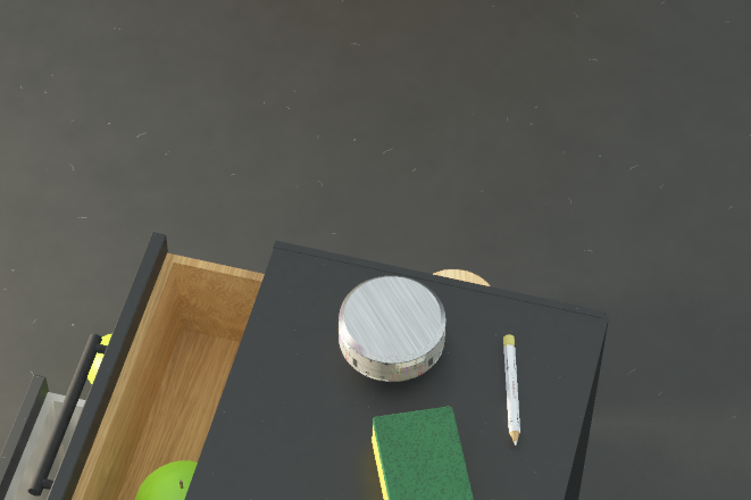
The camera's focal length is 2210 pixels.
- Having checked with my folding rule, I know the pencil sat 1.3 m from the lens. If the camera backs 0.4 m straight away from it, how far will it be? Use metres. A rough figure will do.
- 1.7 m
